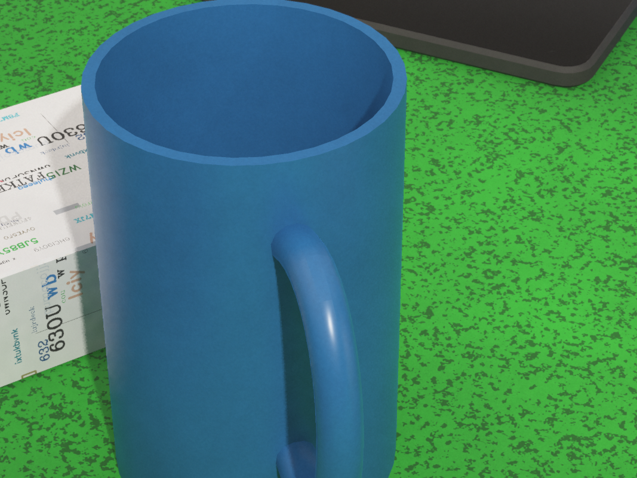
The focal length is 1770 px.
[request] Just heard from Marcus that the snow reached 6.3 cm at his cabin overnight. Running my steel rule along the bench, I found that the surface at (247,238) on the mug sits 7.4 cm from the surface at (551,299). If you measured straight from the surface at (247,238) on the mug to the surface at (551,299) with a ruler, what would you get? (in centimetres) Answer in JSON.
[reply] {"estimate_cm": 7.4}
